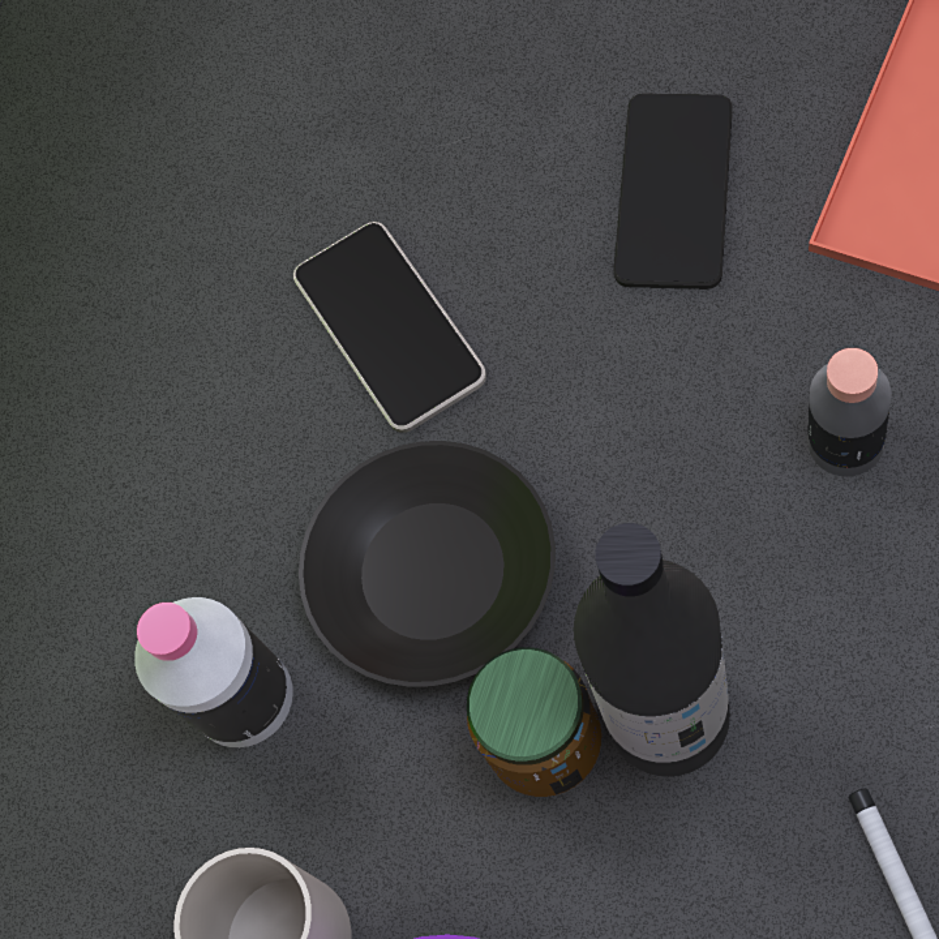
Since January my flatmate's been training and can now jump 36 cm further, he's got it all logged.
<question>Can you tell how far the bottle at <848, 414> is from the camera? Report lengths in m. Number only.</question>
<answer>1.025</answer>
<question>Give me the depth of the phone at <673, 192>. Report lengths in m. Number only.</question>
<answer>1.183</answer>
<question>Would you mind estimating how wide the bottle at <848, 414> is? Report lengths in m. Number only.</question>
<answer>0.048</answer>
